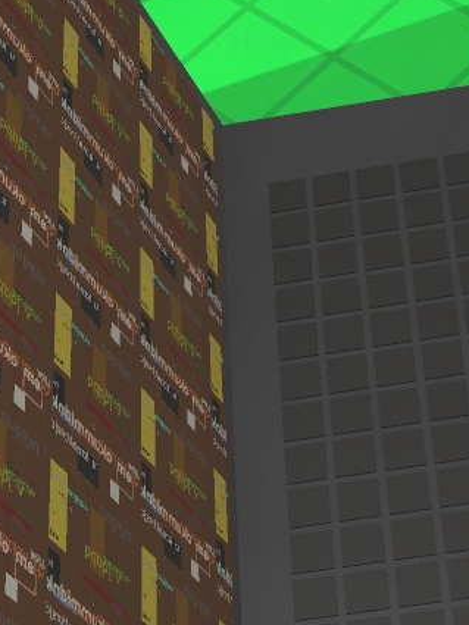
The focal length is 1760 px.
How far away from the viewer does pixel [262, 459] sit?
Roughly 0.68m
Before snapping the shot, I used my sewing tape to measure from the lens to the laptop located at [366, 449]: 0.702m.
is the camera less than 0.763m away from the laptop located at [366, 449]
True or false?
True
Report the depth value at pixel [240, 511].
Roughly 0.699m
